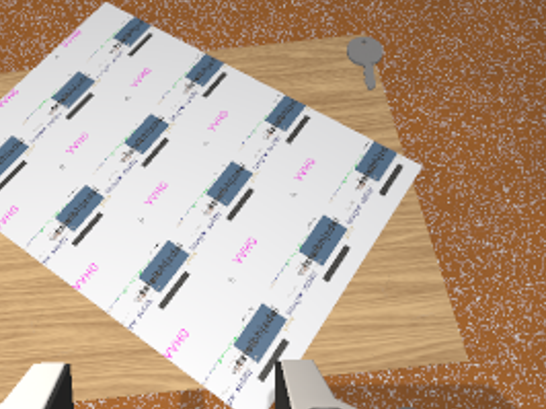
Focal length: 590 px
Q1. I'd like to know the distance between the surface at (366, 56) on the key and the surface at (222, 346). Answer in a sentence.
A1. Going straight from the surface at (366, 56) on the key to the surface at (222, 346) covers 25.2 cm.

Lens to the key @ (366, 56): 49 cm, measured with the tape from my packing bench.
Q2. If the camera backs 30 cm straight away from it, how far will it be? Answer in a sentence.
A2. It works out to 79 cm.

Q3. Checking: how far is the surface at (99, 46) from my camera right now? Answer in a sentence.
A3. The camera depth at the surface at (99, 46) is 48.8 cm.

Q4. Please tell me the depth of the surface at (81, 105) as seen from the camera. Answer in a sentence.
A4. The z-distance from the camera to the surface at (81, 105) is 45.8 cm.

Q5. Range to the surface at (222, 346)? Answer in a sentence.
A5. The camera is separated from the surface at (222, 346) by 37.9 cm.

